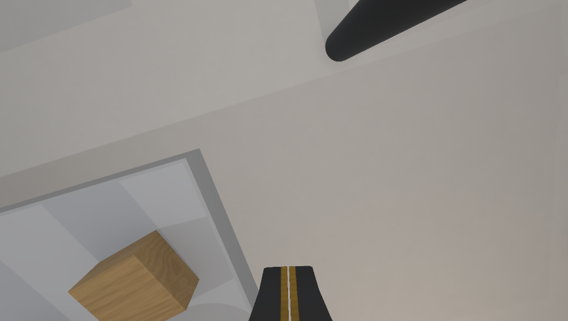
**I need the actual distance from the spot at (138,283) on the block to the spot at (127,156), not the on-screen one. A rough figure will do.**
Around 81 cm, point to point.

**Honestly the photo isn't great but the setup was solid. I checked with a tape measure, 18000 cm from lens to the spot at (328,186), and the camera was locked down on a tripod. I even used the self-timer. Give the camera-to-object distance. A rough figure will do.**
About 84 cm, going by the photo. Is 18000 cm a typo?

